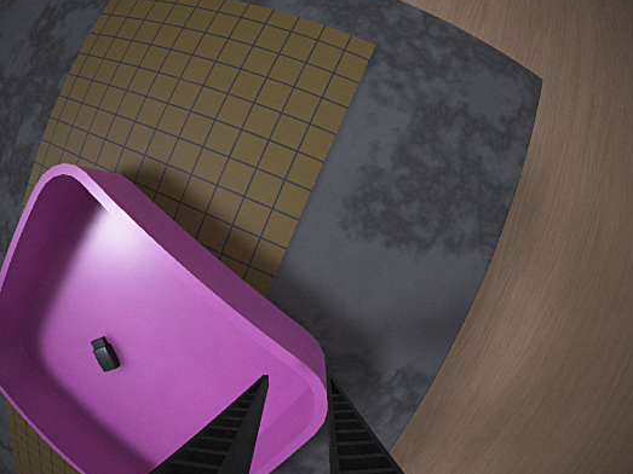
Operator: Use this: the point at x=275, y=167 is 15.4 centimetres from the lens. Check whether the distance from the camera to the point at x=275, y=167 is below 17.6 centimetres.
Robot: yes
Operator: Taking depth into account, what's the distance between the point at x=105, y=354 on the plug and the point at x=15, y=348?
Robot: 8.7 centimetres
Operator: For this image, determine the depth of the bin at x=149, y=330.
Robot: 15.7 centimetres
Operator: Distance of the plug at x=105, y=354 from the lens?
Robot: 15.1 centimetres
